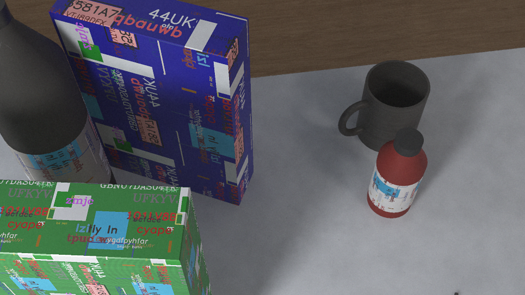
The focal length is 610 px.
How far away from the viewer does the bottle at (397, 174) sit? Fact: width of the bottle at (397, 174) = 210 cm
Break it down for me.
210 cm can't be right, so I'll go by the picture.
Physical span ≈ 5.3 cm
Edge pixels: (375, 163), (420, 181)
Span in the image = √((420 - 375)² + (181 - 163)²) = 48 px
Depth = focal length × physical span / span in the image = 610 × 5.3 / 48 = 67.4 cm
